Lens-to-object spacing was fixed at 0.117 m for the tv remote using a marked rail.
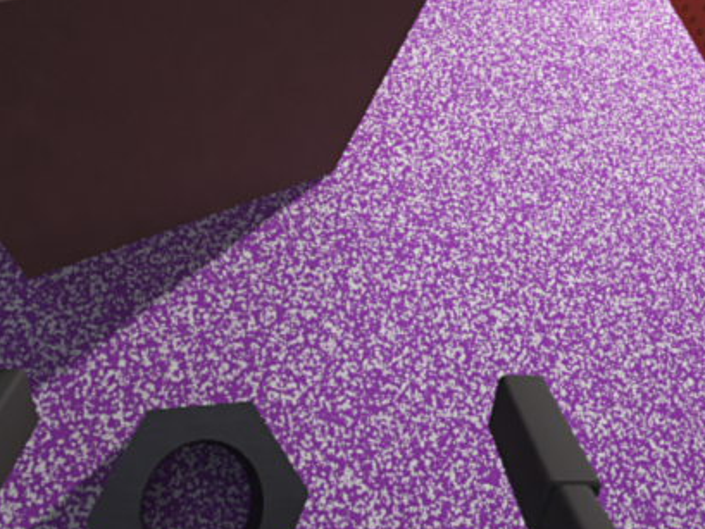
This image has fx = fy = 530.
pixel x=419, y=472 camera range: 0.148 m
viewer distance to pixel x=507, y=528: 0.15 m
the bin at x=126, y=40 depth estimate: 0.075 m
